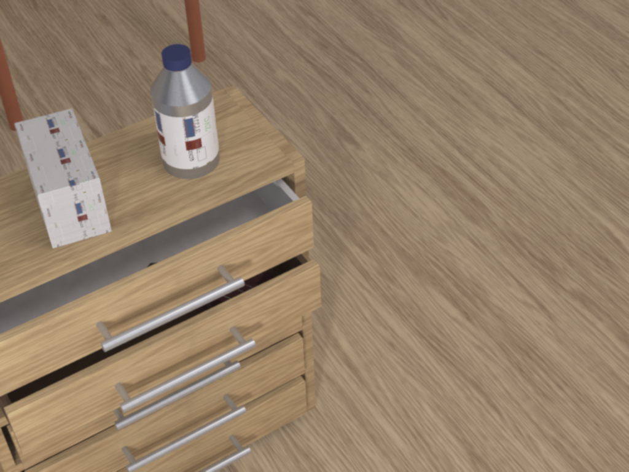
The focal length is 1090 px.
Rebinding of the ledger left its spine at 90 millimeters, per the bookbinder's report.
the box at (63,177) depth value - 1098 millimeters
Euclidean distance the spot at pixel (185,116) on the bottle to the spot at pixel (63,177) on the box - 142 millimeters
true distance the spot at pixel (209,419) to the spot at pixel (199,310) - 181 millimeters
